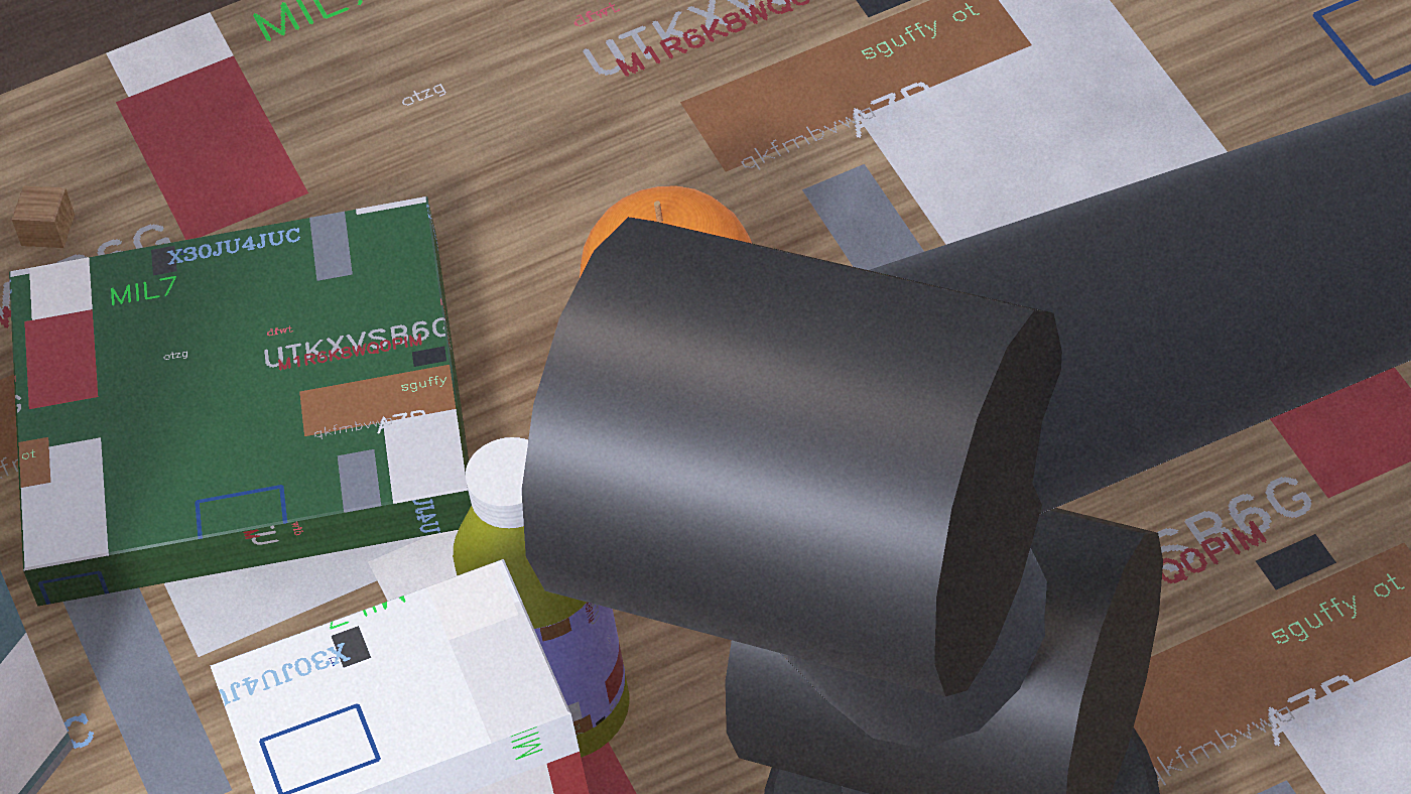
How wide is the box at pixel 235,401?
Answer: Maybe 18 cm.
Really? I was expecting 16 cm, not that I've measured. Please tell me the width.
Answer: Close to 18 cm.
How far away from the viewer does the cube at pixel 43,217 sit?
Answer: Maybe 158 cm.
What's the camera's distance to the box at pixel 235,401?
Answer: The depth is 150 cm.
